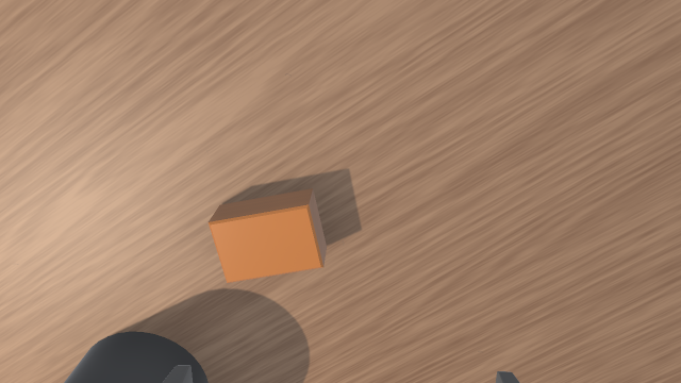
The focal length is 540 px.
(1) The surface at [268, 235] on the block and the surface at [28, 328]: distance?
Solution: 7.3 inches
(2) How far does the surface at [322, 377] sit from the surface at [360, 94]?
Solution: 7.3 inches
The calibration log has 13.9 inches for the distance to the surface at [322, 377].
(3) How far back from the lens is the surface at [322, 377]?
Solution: 13.9 inches
